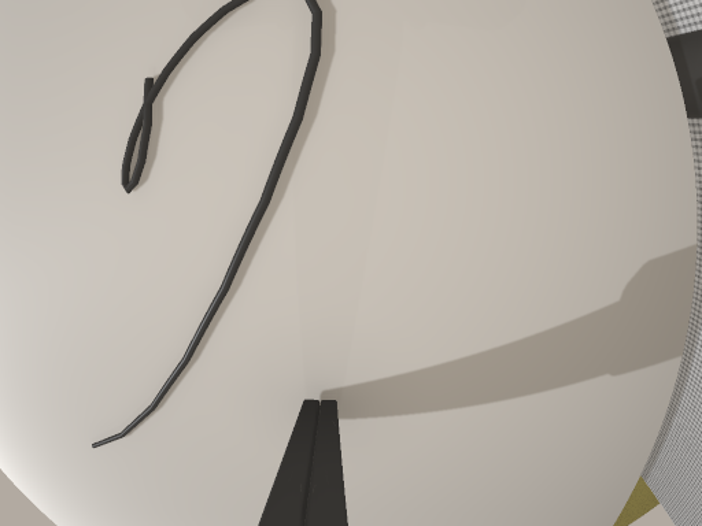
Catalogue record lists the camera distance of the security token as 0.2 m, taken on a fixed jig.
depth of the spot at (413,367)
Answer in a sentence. The camera is separated from the spot at (413,367) by 0.122 m.
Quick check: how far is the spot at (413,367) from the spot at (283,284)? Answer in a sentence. The 3D distance between the spot at (413,367) and the spot at (283,284) comes to 0.06 m.
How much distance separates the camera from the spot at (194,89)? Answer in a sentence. The camera sees the spot at (194,89) at a depth of 0.09 m.
